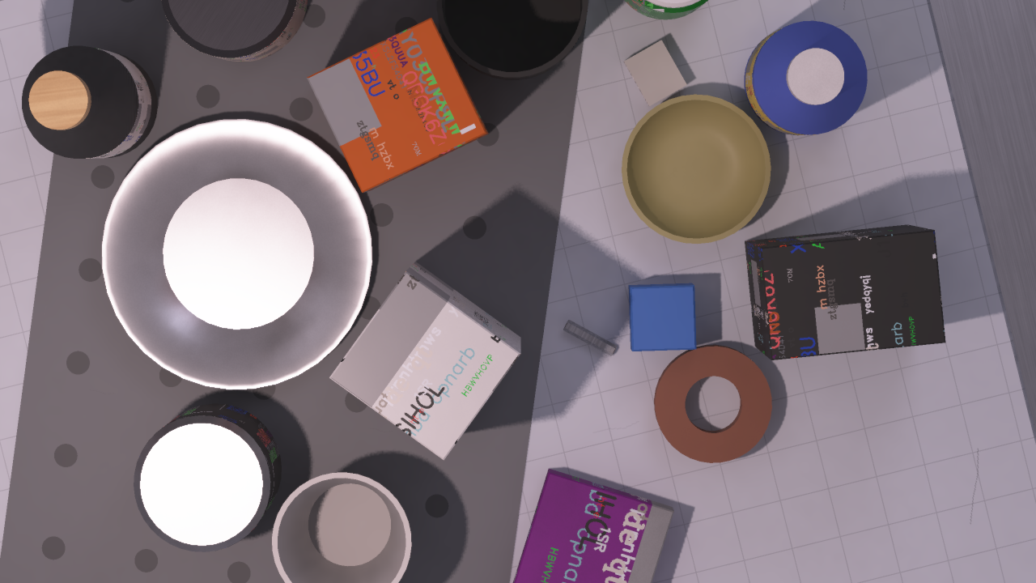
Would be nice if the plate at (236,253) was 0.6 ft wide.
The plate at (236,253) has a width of 0.5 ft.
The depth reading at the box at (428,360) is 7 ft.
